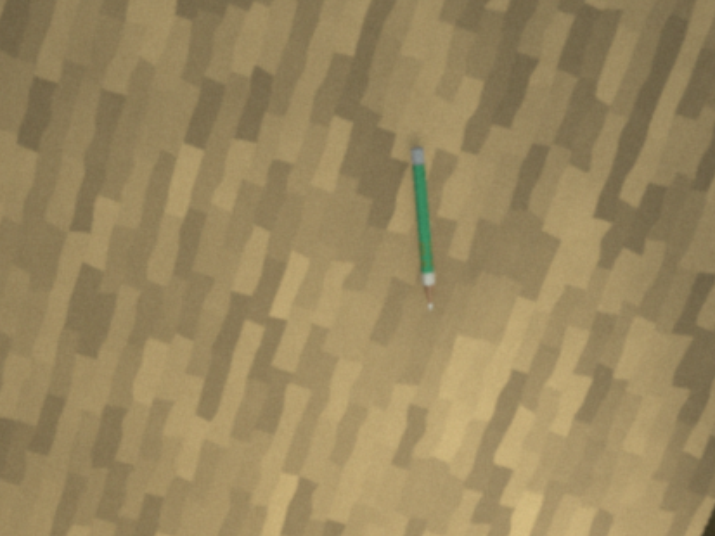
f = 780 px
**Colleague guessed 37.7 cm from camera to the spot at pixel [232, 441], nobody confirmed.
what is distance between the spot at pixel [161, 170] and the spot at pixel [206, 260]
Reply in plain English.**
From the spot at pixel [161, 170] to the spot at pixel [206, 260] it is 5.5 cm.

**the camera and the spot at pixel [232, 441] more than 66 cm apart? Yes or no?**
no

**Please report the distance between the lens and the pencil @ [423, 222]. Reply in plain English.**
The distance between the lens and the pencil @ [423, 222] is 42.3 cm.

